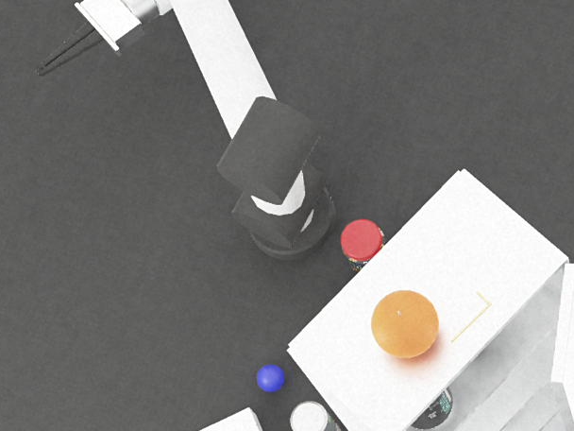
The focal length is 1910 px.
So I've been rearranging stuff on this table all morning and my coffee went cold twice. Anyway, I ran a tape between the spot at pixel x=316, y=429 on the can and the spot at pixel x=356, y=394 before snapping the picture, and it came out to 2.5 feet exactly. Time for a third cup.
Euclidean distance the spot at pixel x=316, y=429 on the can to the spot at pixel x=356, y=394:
2.5 feet.
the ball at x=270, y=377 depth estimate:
12.6 feet.
